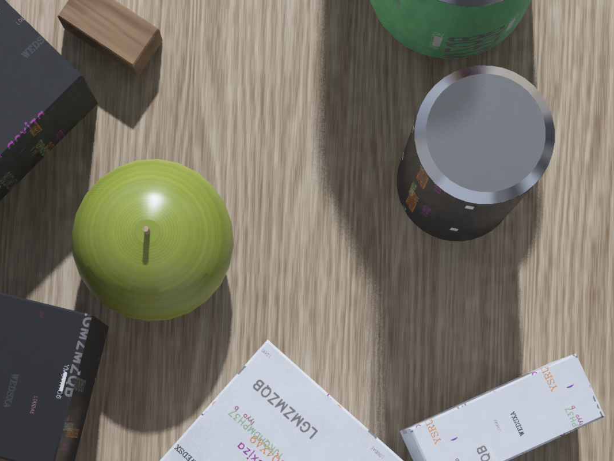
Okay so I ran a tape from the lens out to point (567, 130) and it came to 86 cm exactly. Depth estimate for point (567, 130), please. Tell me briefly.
Using the given value, 86 cm.
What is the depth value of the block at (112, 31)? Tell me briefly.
83.8 cm from the camera.
